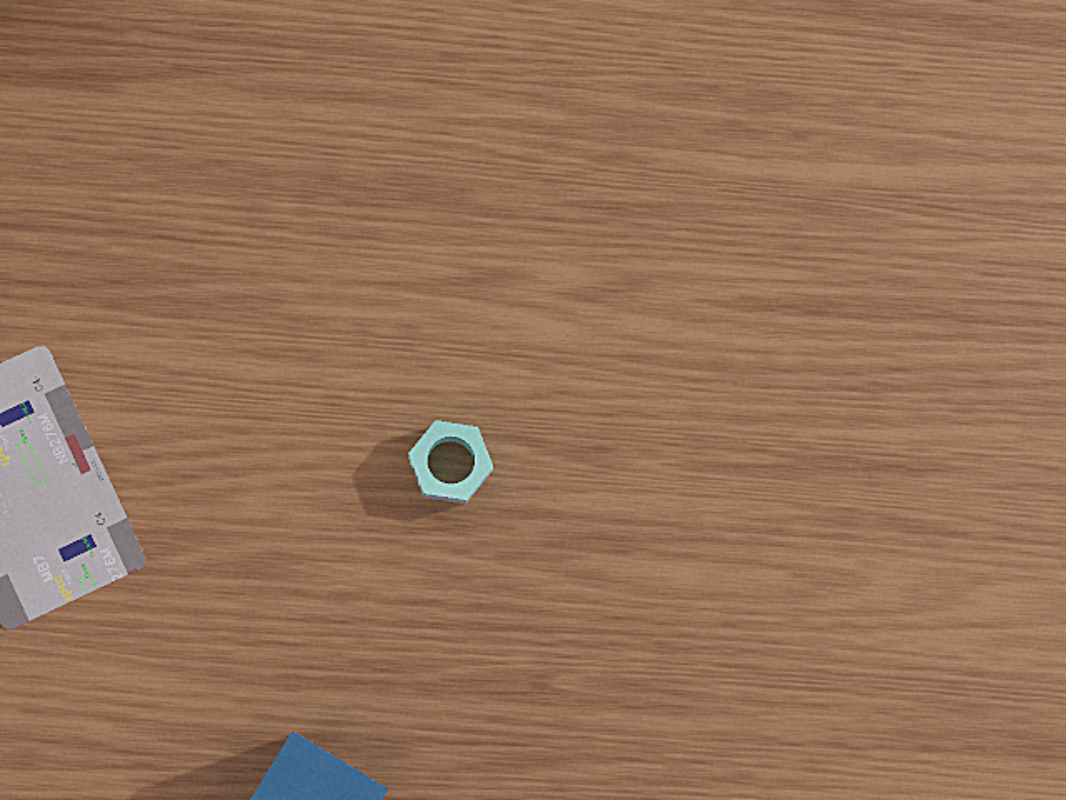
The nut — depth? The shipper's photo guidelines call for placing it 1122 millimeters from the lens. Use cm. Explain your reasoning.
Real size: about 2.5 cm
Endpoints: (422, 439), (479, 485)
Size in the image = sqrt((479 - 422)^2 + (485 - 439)^2) = 73 px
Focal length: about 2530 px
Distance from the camera = focal length * real size / size in the image = 2530 * 2.5 / 73 = 86.6 cm
